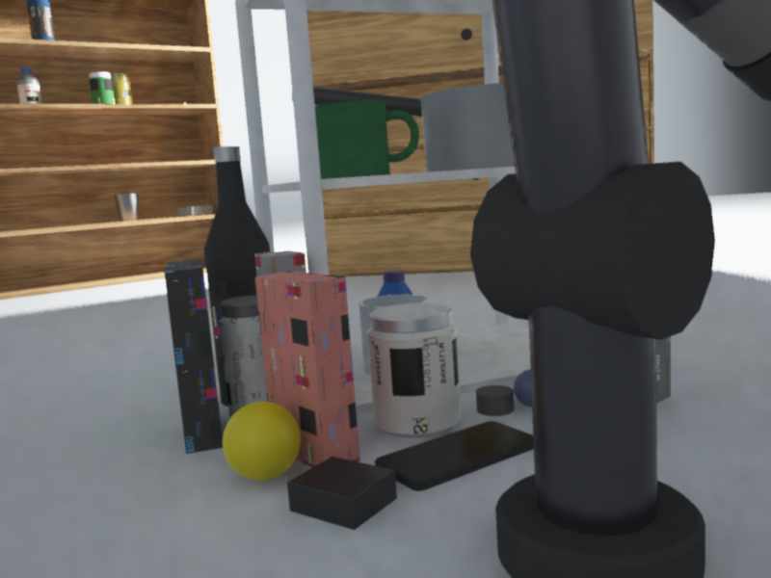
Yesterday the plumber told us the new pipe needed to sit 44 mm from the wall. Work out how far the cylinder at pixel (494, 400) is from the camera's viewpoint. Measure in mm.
Measured from the camera, the cylinder at pixel (494, 400) is 703 mm away.
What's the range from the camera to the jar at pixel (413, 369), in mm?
The camera depth at the jar at pixel (413, 369) is 645 mm.
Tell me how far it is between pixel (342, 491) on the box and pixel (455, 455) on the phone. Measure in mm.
As the crow flies, pixel (342, 491) on the box to pixel (455, 455) on the phone is 131 mm.
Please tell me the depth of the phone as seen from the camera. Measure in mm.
The phone has a depth from the camera of 593 mm.
